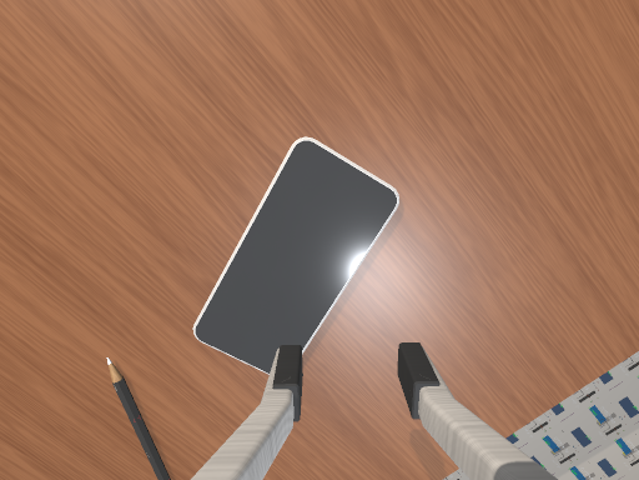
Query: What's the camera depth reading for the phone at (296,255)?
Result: approximately 227 mm
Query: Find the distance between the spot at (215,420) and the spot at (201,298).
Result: approximately 103 mm
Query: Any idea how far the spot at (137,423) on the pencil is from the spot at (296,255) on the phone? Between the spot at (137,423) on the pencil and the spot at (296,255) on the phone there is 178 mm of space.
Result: 178 mm
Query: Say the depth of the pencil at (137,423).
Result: approximately 262 mm
